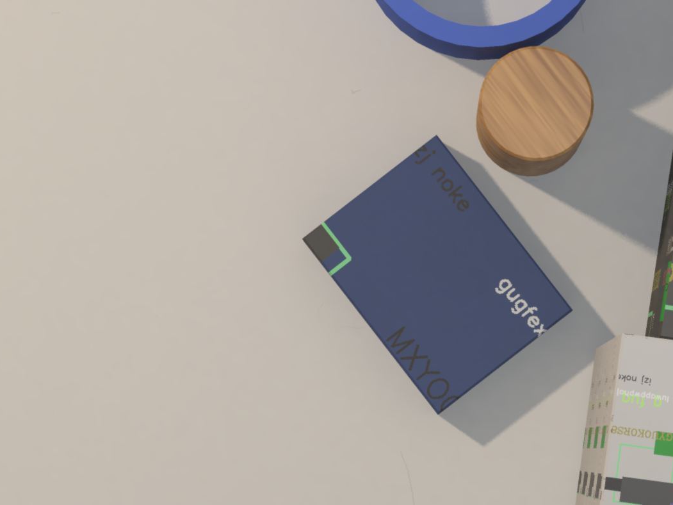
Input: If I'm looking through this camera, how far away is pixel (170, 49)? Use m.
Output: Approximately 1.49 meters.
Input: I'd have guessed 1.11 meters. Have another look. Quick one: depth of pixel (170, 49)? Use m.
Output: Approximately 1.49 meters.
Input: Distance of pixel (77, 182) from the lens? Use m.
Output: Approximately 1.49 meters.
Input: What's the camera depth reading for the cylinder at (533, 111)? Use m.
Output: Approximately 1.4 meters.
